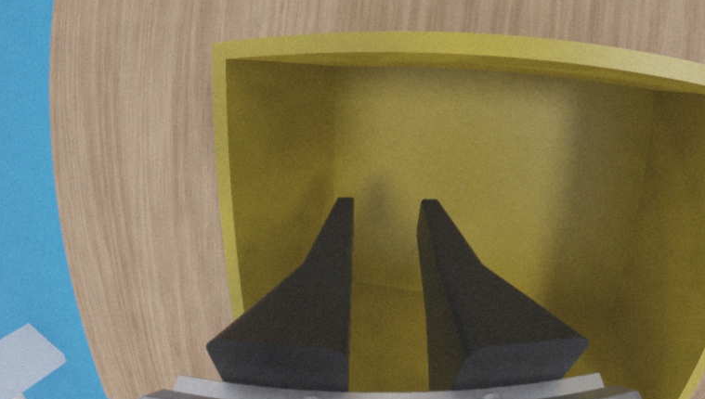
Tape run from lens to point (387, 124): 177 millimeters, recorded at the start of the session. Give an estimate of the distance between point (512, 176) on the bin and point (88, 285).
~370 millimeters.
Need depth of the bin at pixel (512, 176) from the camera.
~165 millimeters.
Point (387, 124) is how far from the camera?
177 millimeters.
